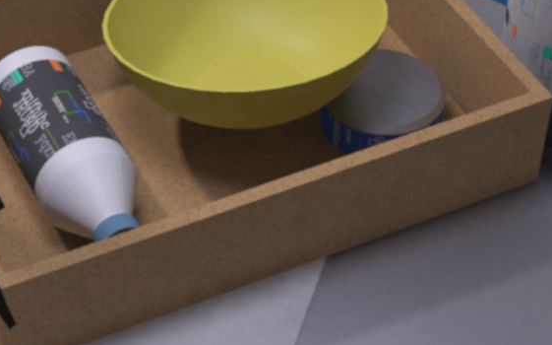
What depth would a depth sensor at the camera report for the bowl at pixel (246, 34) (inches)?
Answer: 45.9 inches
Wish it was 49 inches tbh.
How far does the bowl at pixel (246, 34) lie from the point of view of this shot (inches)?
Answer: 45.9 inches
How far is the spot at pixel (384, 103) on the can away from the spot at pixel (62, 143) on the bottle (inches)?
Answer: 8.8 inches
